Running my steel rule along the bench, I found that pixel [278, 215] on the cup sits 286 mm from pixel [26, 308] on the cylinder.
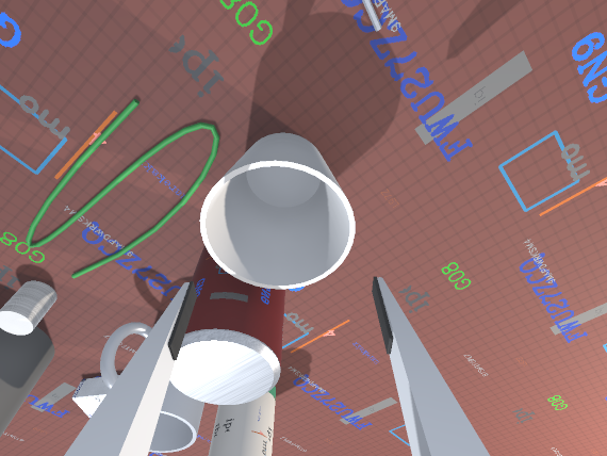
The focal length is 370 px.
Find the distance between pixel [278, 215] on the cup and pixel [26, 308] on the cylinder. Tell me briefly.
Straight line: 286 mm.
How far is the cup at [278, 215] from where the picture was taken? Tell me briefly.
It's 344 mm away.
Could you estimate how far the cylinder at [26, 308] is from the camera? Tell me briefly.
385 mm from the camera.
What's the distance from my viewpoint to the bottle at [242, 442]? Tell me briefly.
The camera is 432 mm from the bottle at [242, 442].
